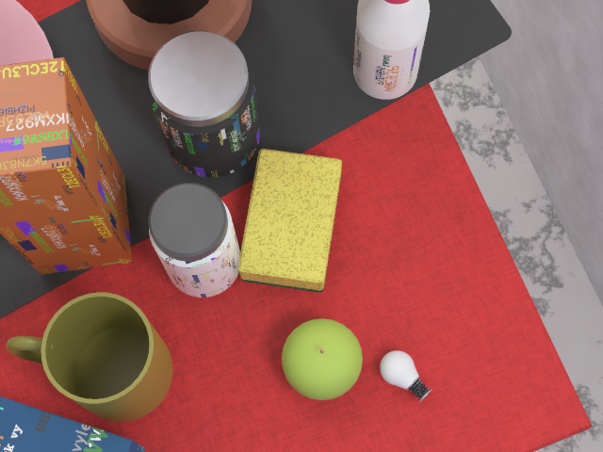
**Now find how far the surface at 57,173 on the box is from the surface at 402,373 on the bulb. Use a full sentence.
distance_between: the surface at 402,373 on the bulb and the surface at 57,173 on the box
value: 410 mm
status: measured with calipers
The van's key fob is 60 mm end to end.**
The direct distance between the surface at 402,373 on the bulb and the surface at 57,173 on the box works out to 410 mm.

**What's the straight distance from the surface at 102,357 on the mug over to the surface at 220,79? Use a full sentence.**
Taking depth into account, the surface at 102,357 on the mug and the surface at 220,79 are 321 mm apart.

